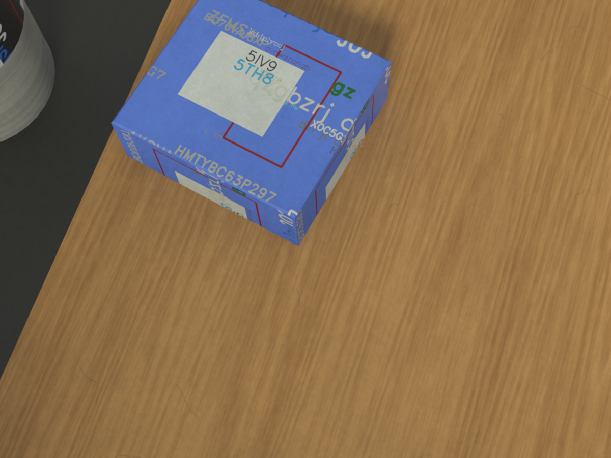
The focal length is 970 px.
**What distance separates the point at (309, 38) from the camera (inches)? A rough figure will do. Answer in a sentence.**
The scene depth at the point at (309, 38) is 14 in.

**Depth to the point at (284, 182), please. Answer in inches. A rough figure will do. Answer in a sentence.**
The distance between the lens and the point at (284, 182) is 13 in.

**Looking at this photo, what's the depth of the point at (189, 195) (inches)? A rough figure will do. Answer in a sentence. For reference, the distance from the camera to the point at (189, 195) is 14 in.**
Measured from the camera, the point at (189, 195) is 14 in away.

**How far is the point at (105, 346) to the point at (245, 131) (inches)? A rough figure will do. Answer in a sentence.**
Between the point at (105, 346) and the point at (245, 131), the distance is 4 in.

